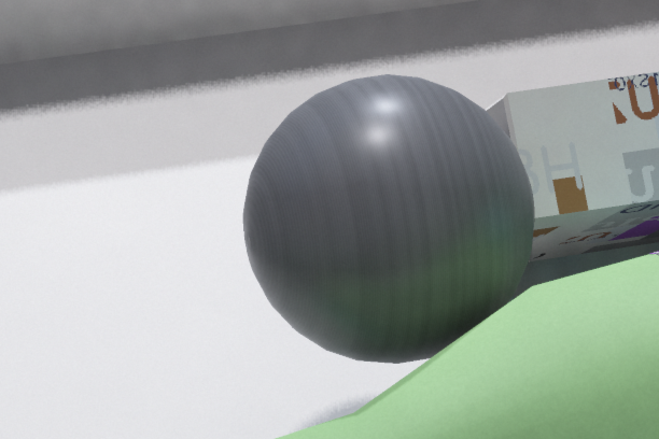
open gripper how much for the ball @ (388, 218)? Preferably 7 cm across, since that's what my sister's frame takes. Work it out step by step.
Depth ≈ 60.6 cm
Opposite edges: (268, 299), (504, 133)
Size in the image = √((504 − 268)² + (299 − 133)²) = 289 px
Focal length ≈ 3140 px
True size = depth × size in the image / focal length = 60.6 × 289 / 3140 = 5.6 cm
